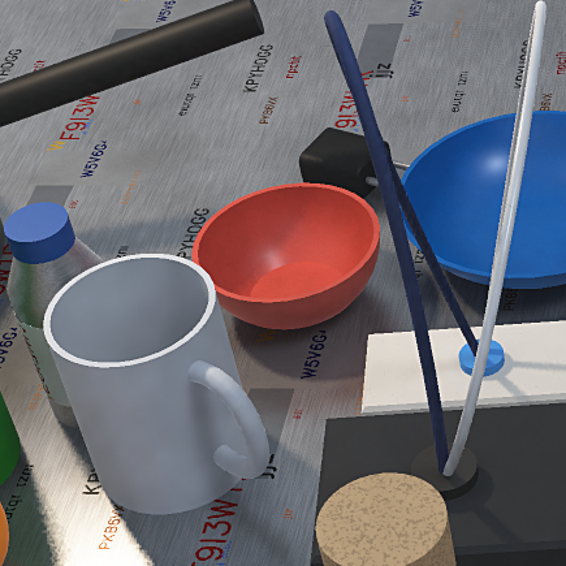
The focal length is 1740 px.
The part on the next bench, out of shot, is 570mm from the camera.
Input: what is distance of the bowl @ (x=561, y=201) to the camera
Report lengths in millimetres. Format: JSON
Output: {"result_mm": 960}
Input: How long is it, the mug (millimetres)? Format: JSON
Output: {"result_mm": 122}
